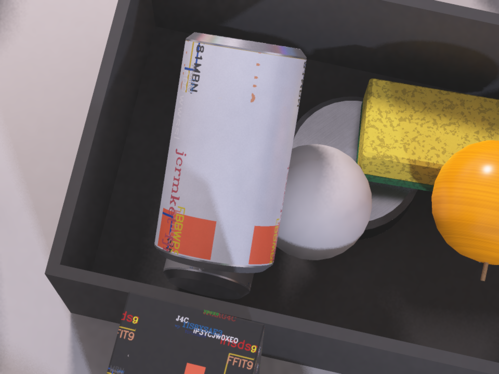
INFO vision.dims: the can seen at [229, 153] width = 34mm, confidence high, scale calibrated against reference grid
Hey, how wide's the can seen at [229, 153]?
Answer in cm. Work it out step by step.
Actual size ≈ 3.4 cm, as given
Answer: 3.4 cm
